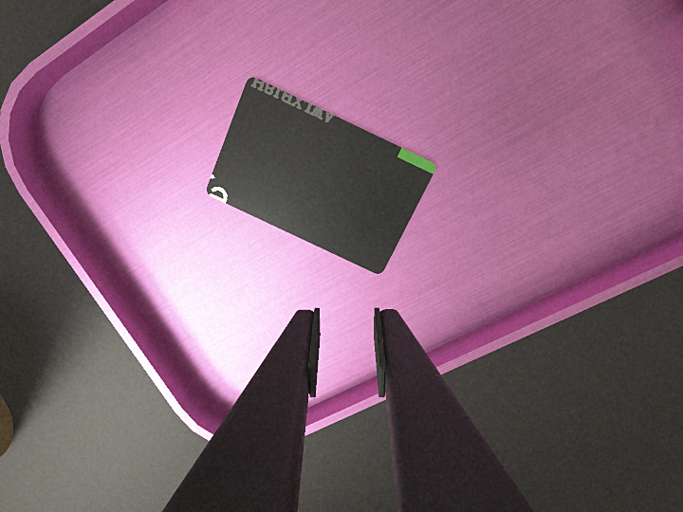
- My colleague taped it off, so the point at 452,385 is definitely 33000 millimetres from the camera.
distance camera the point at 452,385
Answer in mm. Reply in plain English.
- I think there's been a mix-up: it looks like 236 millimetres, not 33000 millimetres.
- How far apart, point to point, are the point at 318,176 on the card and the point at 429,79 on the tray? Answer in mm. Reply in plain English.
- Looks like 60 millimetres.
